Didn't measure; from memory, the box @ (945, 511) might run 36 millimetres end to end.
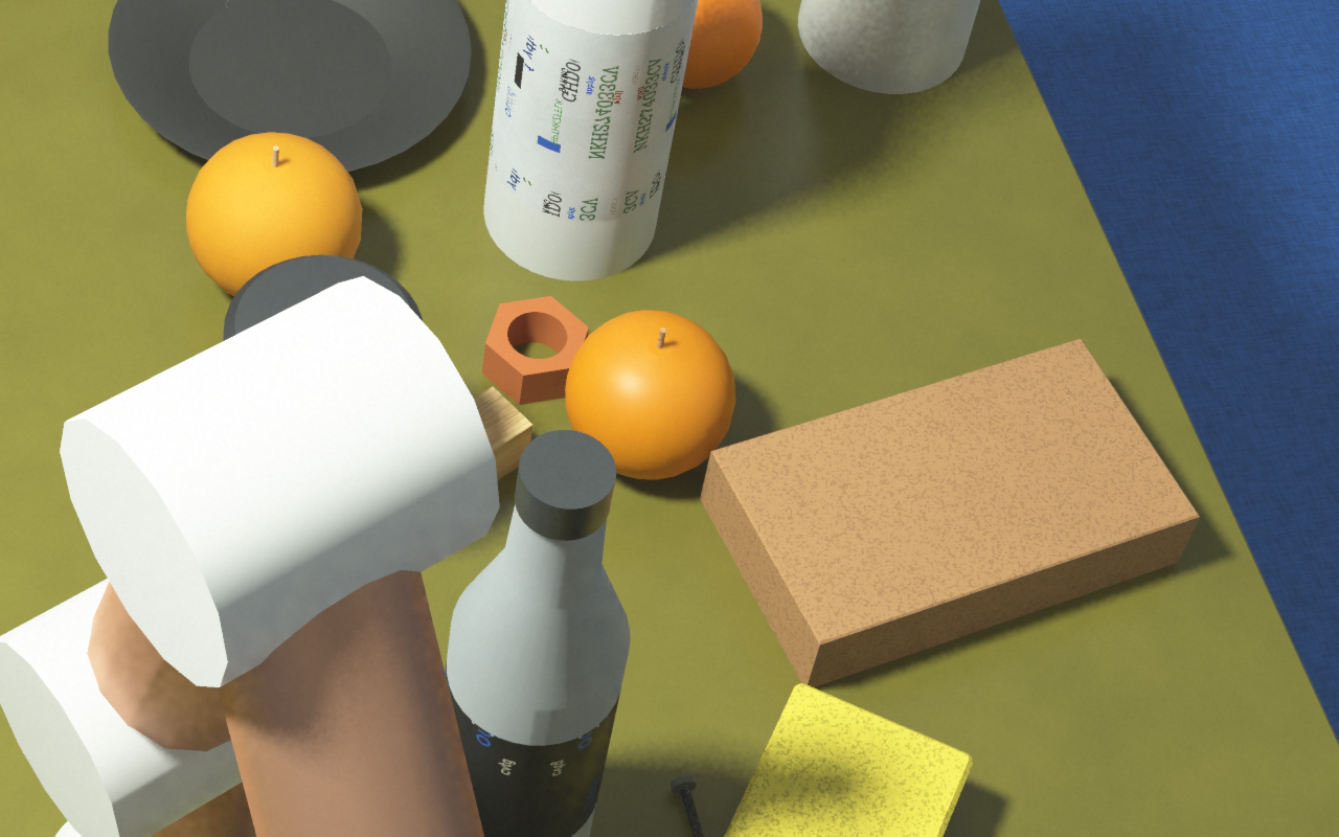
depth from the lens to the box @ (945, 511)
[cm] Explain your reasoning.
Physical span ≈ 17.8 cm
Edges: (743, 576), (1146, 437)
Apparent span = √((1146 − 743)² + (576 − 437)²) = 426 px
Focal length ≈ 2800 px
Depth = focal length × physical span ÷ apparent span = 2800 × 17.8 ÷ 426 = 117.0 cm
